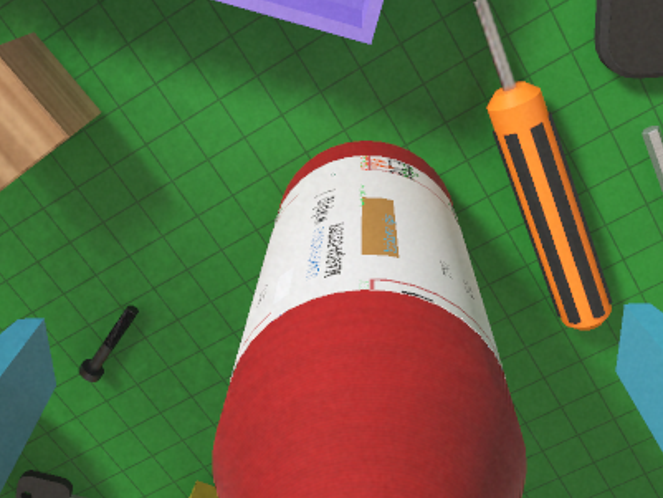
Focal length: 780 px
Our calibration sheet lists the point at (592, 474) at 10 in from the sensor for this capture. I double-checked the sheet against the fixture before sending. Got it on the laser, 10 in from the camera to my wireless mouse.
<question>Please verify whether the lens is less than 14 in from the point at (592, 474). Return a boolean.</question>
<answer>True</answer>
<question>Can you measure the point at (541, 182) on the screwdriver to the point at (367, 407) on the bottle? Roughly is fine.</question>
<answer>~4 in</answer>
